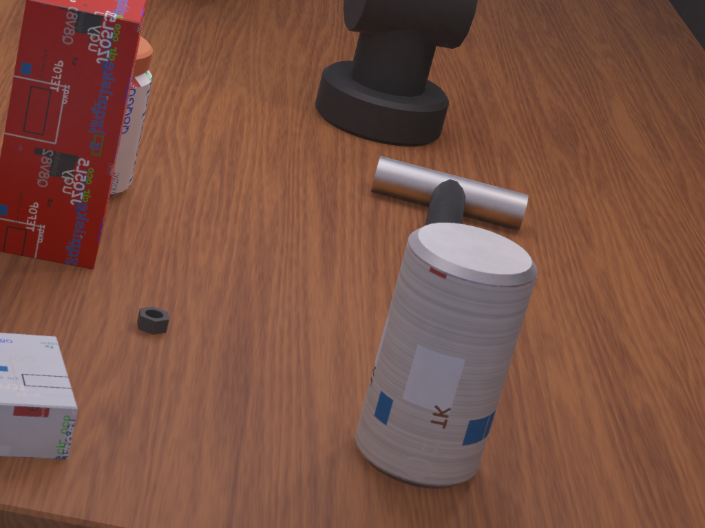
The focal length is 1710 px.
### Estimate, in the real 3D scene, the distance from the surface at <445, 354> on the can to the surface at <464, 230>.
Straight line: 6.9 centimetres.

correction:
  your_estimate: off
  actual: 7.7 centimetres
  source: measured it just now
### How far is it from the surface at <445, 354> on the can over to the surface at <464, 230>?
No need to estimate: it's 7.7 centimetres.

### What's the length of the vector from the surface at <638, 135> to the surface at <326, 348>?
Straight line: 69.5 centimetres.

